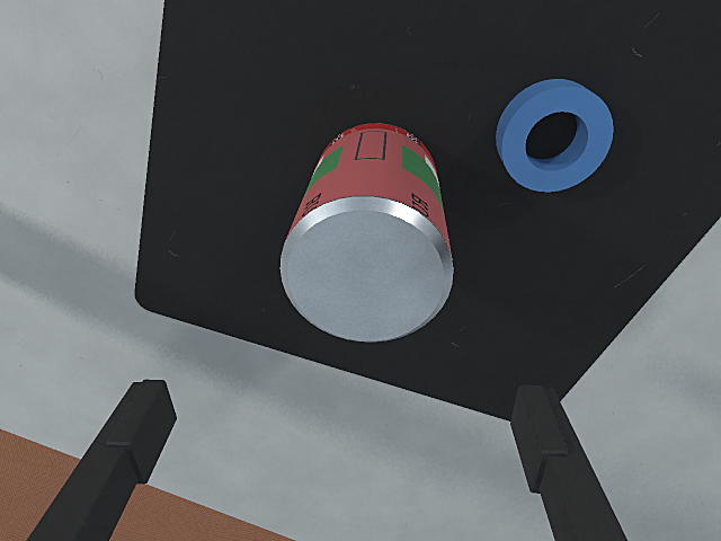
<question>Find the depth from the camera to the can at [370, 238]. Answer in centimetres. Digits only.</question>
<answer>19</answer>
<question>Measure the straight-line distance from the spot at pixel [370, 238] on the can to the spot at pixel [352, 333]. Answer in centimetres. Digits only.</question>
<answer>5</answer>
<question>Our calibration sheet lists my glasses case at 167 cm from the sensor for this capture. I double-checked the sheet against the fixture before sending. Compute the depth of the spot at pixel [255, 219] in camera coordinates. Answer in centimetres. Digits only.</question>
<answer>31</answer>
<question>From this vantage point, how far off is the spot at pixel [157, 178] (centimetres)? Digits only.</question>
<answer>30</answer>
